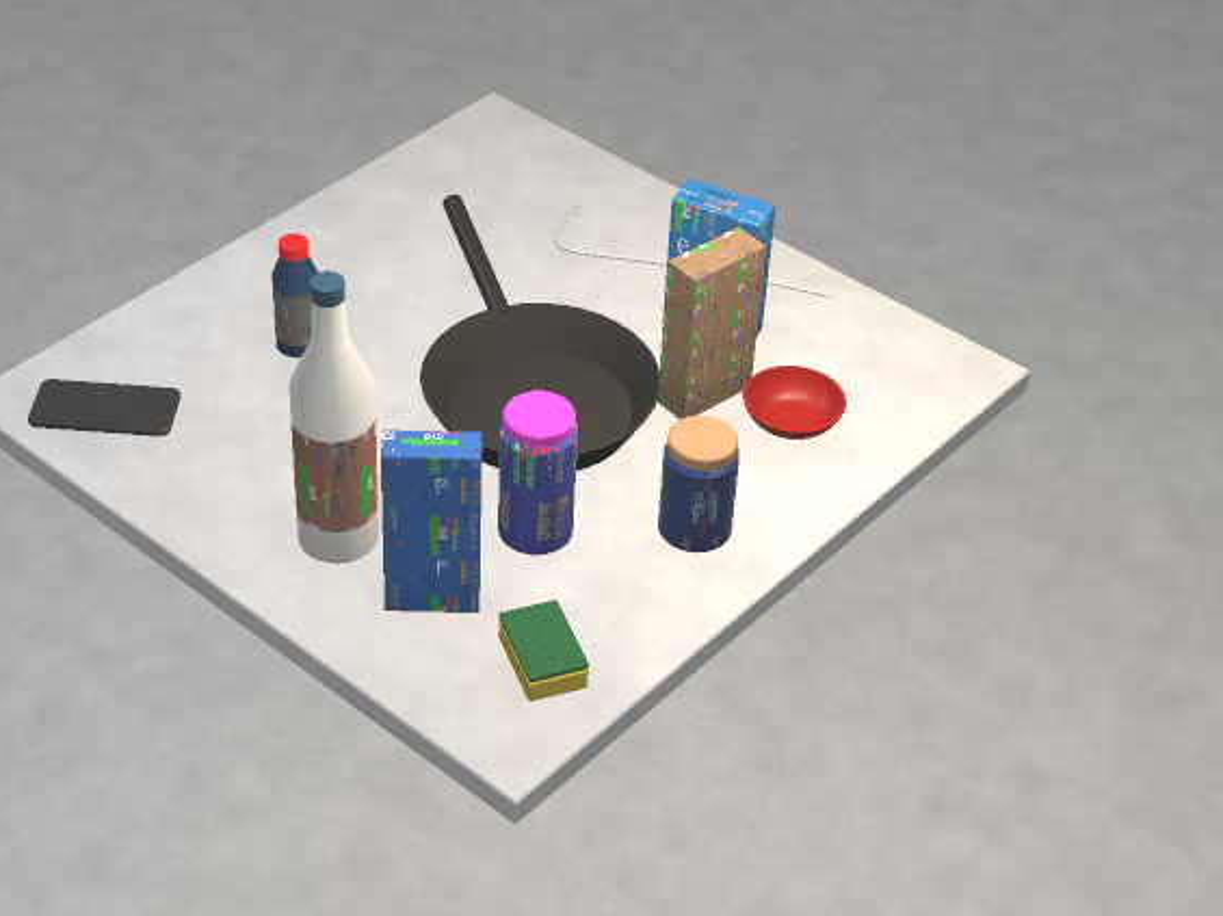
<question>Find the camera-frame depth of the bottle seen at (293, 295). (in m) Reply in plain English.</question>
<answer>Looks like 2.33 metres.</answer>
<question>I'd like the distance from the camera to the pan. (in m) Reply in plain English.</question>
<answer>Close to 2.38 metres.</answer>
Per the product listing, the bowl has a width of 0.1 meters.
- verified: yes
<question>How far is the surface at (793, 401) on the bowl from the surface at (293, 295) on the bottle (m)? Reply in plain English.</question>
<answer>Straight line: 0.51 metres.</answer>
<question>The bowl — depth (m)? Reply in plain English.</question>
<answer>The camera is 2.31 metres from the bowl.</answer>
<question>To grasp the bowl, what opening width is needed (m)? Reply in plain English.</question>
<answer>The stated value is 0.1 metres.</answer>
